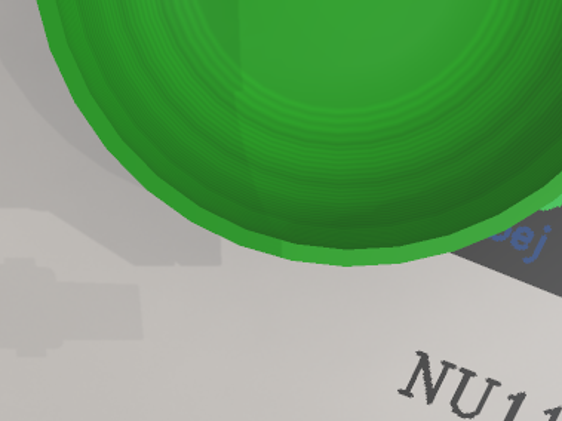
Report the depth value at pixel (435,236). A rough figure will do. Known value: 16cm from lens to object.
16cm
